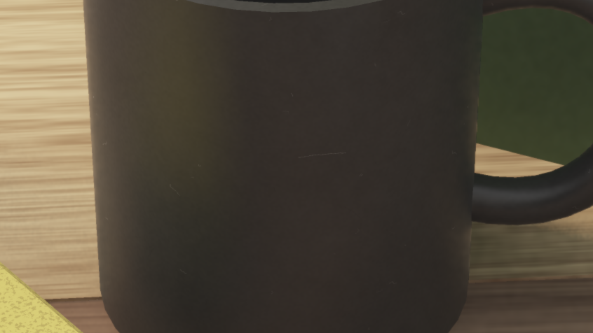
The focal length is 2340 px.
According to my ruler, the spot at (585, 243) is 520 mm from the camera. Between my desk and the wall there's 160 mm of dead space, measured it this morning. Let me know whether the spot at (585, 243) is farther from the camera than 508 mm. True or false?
true
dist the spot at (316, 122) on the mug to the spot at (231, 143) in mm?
~17 mm
